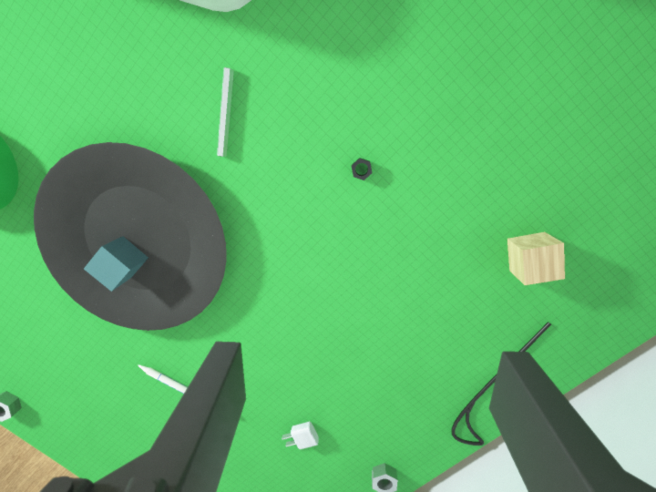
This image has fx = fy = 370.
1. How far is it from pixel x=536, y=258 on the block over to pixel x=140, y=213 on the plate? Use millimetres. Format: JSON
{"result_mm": 412}
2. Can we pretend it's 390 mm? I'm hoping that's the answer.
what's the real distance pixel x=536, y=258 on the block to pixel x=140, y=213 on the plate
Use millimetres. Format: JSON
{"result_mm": 412}
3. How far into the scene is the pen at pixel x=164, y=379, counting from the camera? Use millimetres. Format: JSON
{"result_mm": 468}
